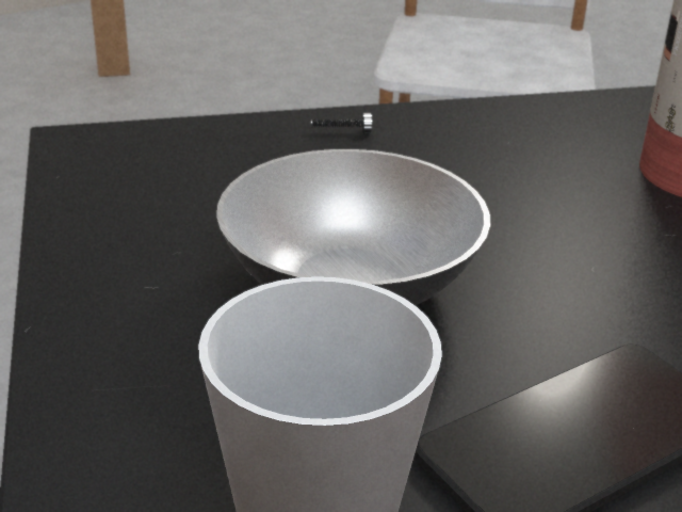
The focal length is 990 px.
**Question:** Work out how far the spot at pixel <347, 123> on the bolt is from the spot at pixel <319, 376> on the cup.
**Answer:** approx. 13.5 inches

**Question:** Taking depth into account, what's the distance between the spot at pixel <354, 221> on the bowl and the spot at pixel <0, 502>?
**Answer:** approx. 10.3 inches

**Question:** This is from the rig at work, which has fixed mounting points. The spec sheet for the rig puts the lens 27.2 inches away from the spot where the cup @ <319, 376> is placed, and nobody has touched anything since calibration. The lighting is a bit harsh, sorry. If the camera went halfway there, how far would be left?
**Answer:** 13.6 inches

